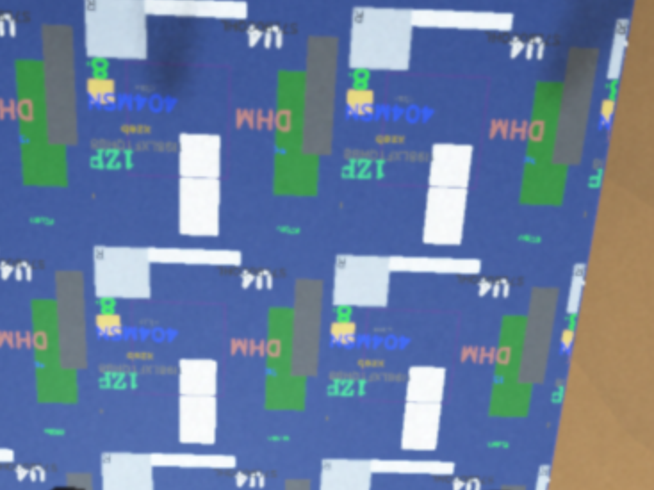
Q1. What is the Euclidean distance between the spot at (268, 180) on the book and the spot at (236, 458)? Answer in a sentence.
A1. The spot at (268, 180) on the book and the spot at (236, 458) are 0.07 m apart.

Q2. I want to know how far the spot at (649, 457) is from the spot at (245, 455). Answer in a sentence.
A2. The direct distance between the spot at (649, 457) and the spot at (245, 455) works out to 0.103 m.

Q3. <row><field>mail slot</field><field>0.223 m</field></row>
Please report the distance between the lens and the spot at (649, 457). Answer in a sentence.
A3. The depth of the spot at (649, 457) is 0.215 m.

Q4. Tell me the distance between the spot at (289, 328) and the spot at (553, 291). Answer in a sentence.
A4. A straight line from the spot at (289, 328) to the spot at (553, 291) would be 0.059 m long.

